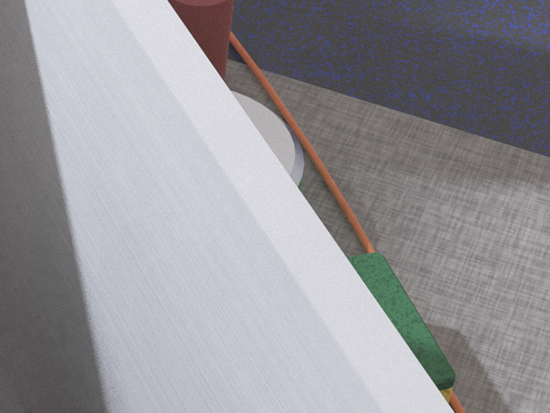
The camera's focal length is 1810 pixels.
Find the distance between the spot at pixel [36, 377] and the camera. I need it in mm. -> 613 mm
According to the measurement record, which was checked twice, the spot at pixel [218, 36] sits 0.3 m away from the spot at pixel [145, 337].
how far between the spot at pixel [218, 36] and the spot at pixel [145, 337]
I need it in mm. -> 300 mm
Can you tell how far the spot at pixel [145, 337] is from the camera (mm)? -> 502 mm
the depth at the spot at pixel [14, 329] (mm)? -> 632 mm
